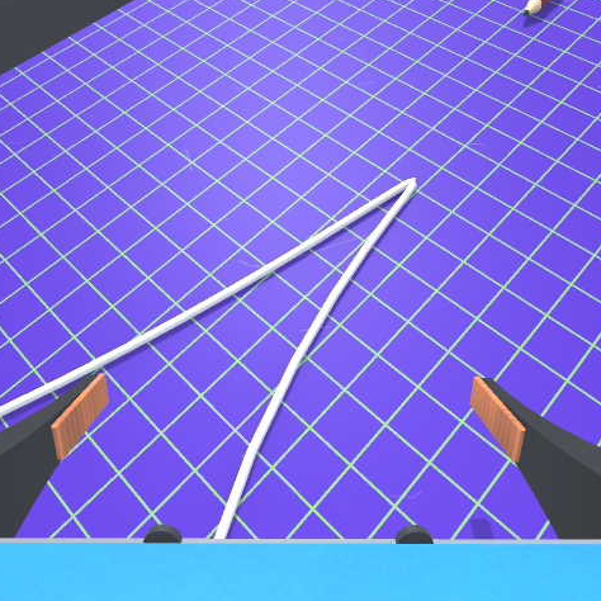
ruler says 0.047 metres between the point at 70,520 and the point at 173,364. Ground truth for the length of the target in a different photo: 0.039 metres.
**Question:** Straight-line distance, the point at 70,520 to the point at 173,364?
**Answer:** 0.047 metres

